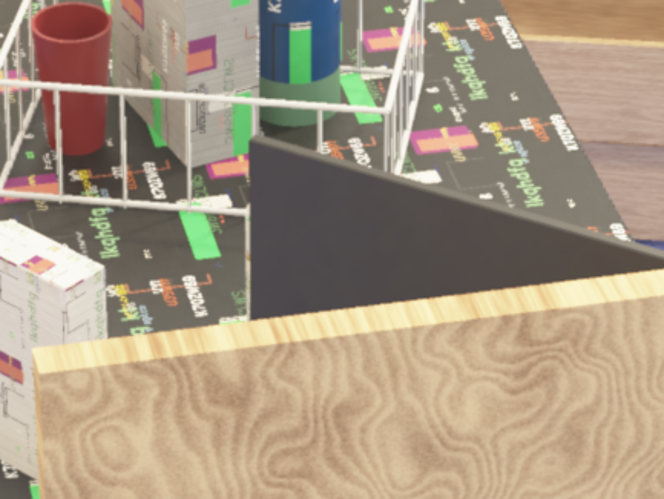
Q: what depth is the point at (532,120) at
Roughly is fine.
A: 2.9 meters
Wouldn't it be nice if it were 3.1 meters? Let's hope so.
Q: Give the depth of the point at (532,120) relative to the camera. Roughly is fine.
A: 2.9 meters
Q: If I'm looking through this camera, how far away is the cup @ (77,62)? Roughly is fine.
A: 2.8 meters
